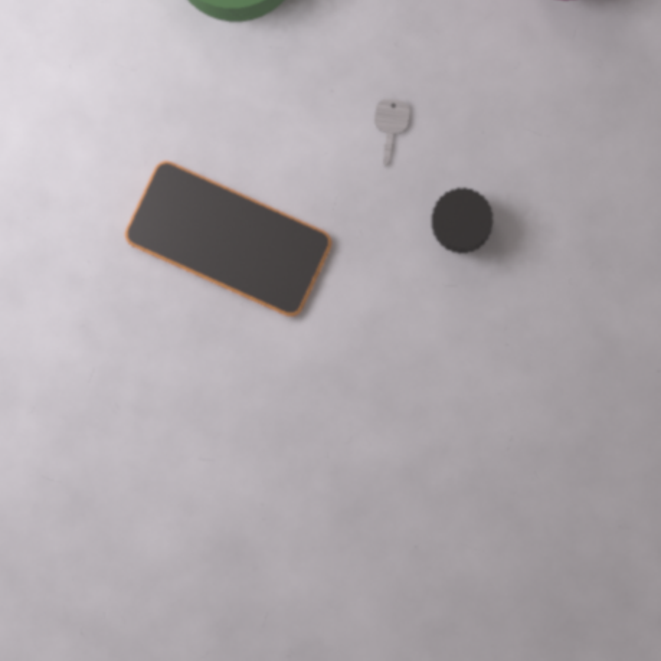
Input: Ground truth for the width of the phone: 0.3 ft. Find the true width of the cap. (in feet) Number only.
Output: 0.2
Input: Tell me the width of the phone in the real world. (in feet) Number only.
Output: 0.3
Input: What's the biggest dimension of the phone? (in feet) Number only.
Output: 0.6
